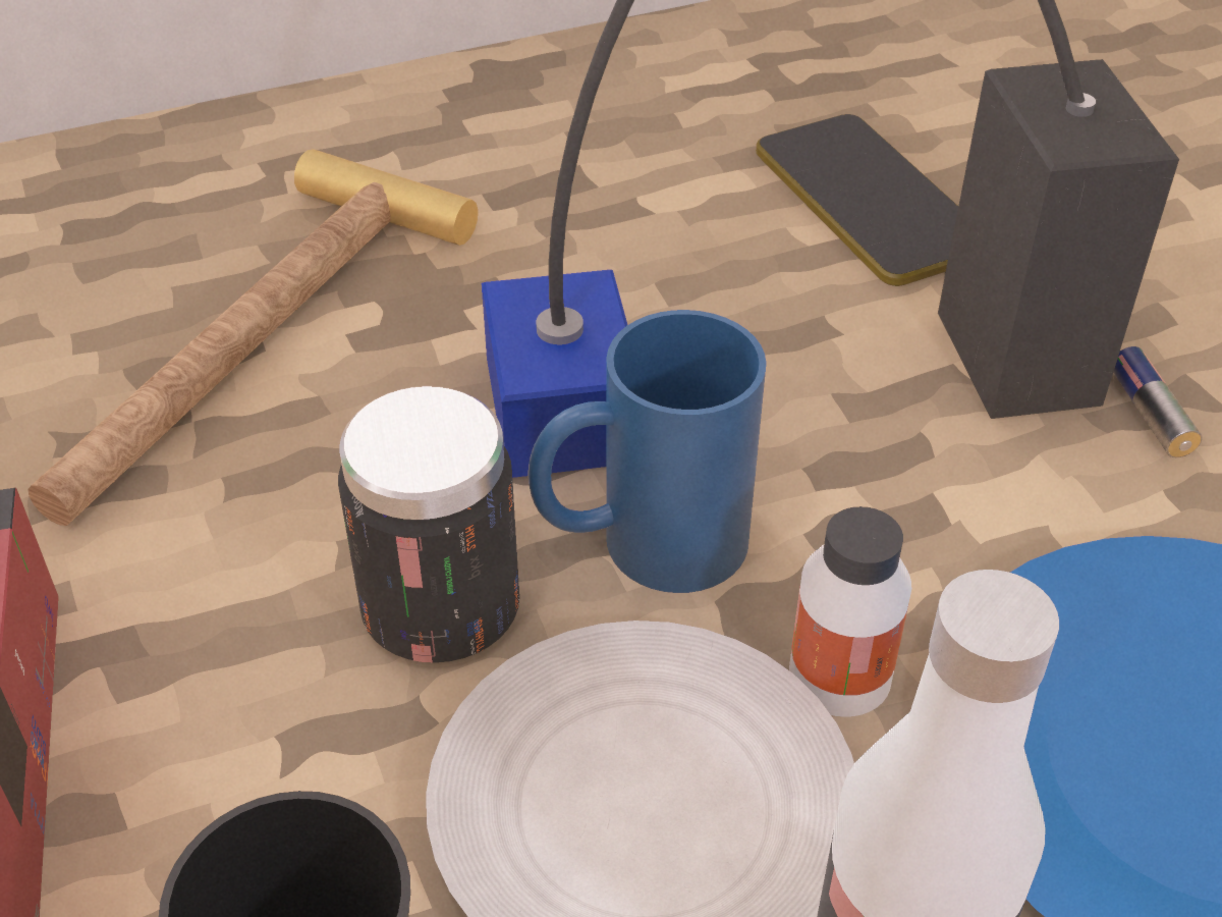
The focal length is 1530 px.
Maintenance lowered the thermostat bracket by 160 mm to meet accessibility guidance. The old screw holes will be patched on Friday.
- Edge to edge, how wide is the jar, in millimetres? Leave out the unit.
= 69
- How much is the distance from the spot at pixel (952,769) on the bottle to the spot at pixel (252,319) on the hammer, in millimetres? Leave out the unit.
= 501
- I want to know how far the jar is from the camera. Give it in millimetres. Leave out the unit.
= 601
